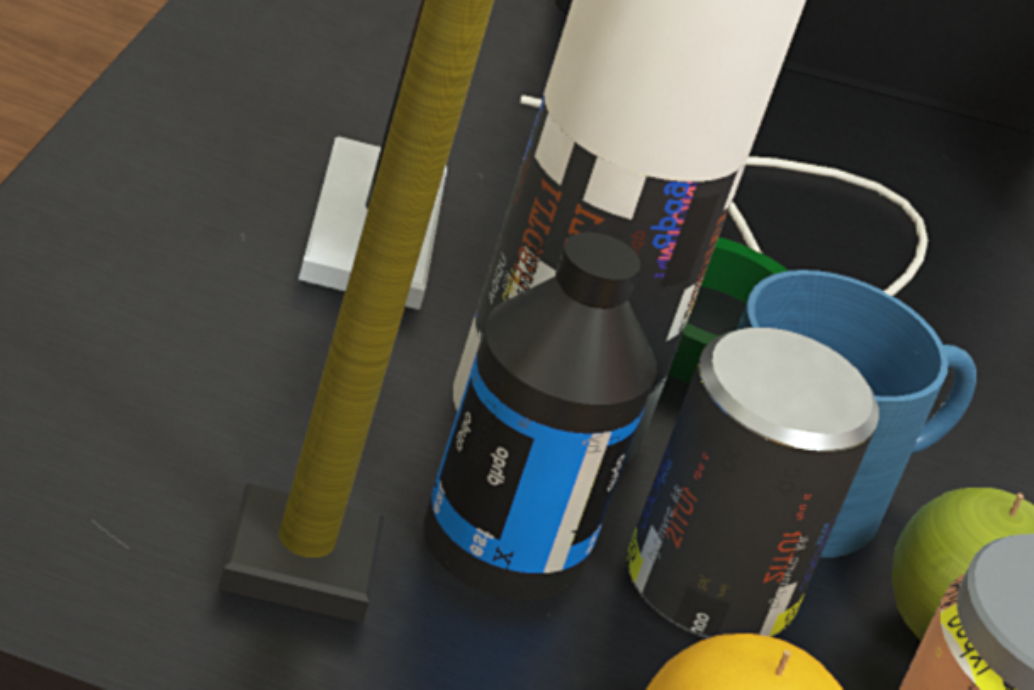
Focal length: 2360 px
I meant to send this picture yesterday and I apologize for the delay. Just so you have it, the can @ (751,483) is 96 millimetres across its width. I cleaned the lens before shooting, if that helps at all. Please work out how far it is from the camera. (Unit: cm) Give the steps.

Real size = 9.6 cm (as stated)
Endpoints: (666, 452), (834, 519)
Apparent size = √((834 − 666)² + (519 − 452)²) = 181 px
Depth = focal length × real size ÷ apparent size = 2360 × 9.6 ÷ 181 = 125.2 cm
